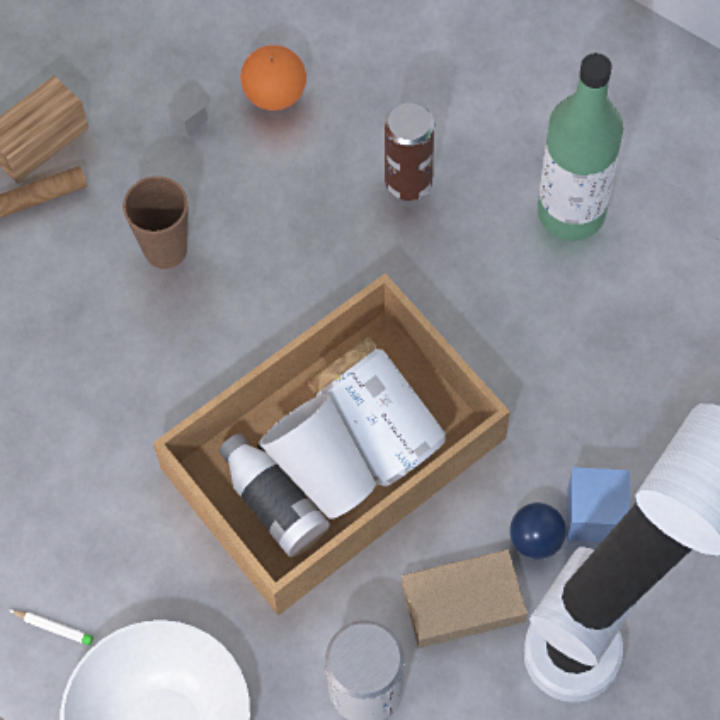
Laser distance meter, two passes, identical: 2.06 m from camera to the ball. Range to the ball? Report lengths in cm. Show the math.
Depth = 206.0 cm, as given
So the depth is 206.0 cm.
